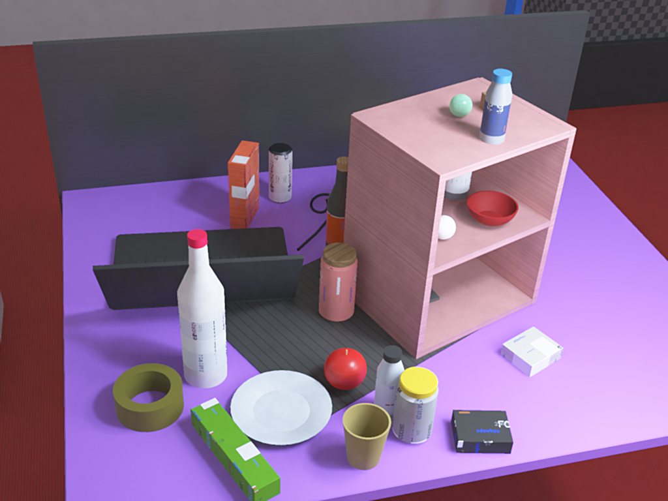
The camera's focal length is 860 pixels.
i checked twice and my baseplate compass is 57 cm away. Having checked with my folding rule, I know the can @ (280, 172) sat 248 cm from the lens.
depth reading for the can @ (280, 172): 248 cm
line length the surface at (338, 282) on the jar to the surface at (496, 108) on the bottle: 55 cm
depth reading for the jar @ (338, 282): 204 cm
